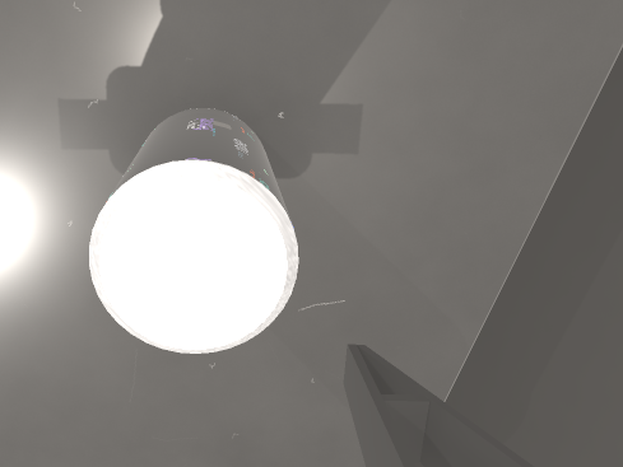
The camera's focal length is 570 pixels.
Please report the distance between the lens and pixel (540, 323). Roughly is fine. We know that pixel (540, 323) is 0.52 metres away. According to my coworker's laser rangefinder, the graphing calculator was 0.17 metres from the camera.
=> 0.52 metres
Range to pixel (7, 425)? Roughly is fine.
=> Roughly 0.32 metres
